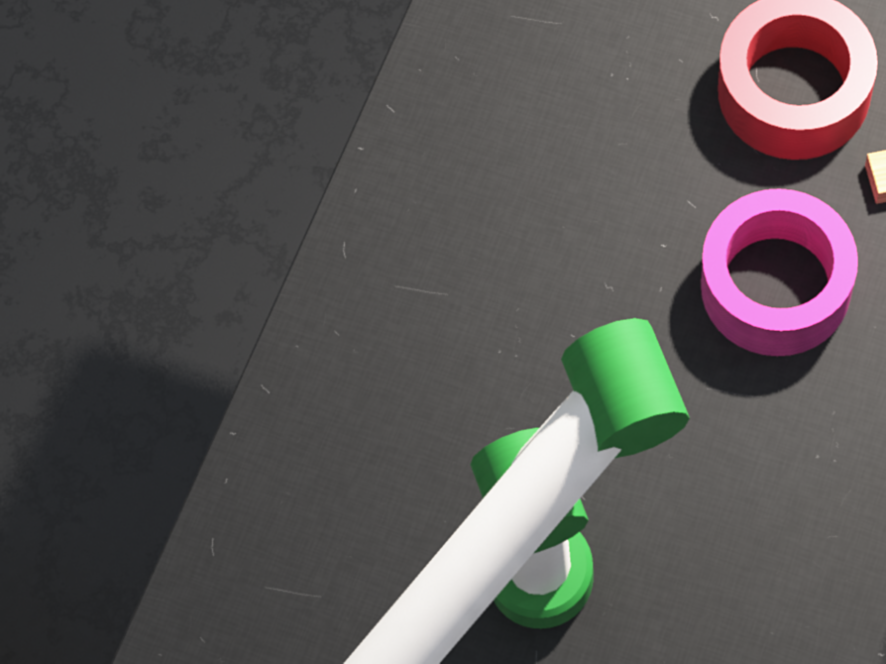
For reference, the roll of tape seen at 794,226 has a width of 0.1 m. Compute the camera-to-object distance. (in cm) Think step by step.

Physical span = 10.0 cm (from the question)
Endpoints: (703, 266), (854, 278)
Apparent span = √((854 − 703)² + (278 − 266)²) = 151 px
Focal length ≈ 2220 px
Distance = focal length × physical span / apparent span = 2220 × 10.0 / 151 = 147.0 cm
